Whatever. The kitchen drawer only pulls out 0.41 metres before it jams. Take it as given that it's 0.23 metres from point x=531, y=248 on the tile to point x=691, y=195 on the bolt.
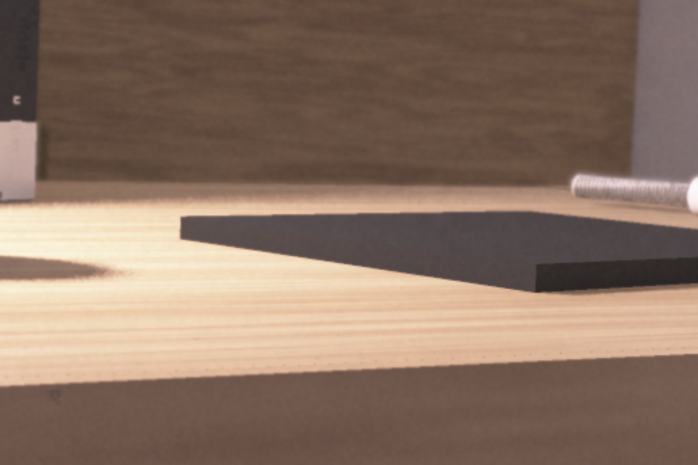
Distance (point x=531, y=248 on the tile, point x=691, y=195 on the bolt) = 0.23 metres
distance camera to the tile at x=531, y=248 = 0.39 metres
